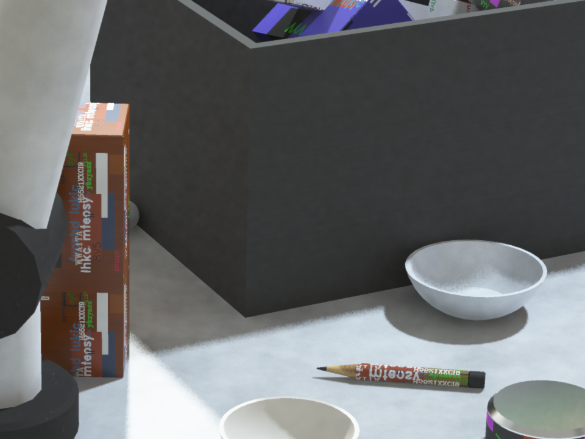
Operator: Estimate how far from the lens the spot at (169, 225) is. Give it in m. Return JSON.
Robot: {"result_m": 2.07}
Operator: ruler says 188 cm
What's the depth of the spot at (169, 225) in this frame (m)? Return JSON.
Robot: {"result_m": 1.88}
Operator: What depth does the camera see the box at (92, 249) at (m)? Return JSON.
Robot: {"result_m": 1.66}
